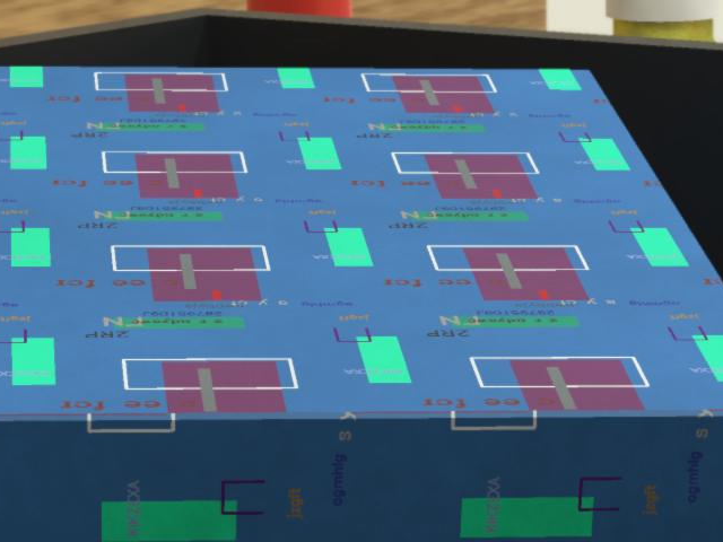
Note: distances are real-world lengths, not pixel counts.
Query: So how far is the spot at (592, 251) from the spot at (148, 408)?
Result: 4.4 inches or so.
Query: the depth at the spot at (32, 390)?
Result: It's 19.8 inches away.
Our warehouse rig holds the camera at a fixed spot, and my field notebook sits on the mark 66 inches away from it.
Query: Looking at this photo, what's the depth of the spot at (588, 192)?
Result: Estimated at 24 inches.
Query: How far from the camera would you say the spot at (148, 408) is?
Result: 19.6 inches or so.
